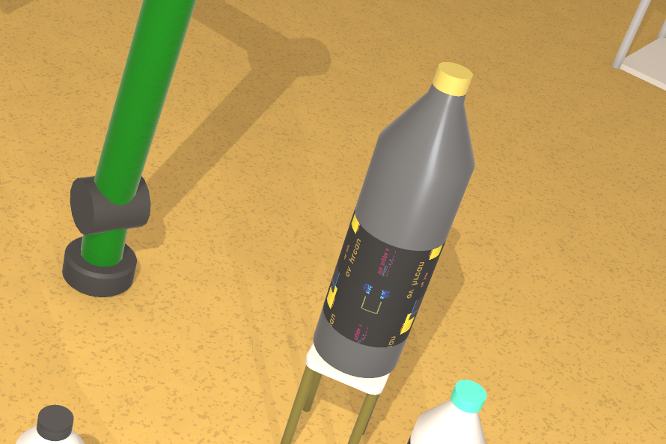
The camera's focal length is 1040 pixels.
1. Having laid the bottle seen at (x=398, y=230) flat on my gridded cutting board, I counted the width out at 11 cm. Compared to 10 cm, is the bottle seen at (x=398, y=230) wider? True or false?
True.
